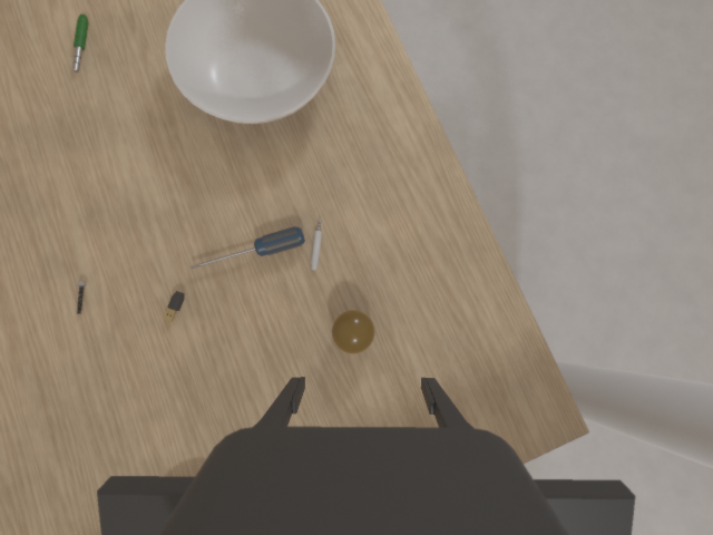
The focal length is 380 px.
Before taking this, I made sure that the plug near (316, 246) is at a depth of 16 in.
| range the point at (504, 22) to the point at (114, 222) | 50.7 in |
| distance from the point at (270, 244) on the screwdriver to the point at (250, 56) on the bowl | 9 in |
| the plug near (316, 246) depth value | 16 in |
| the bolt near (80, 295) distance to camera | 15.5 in |
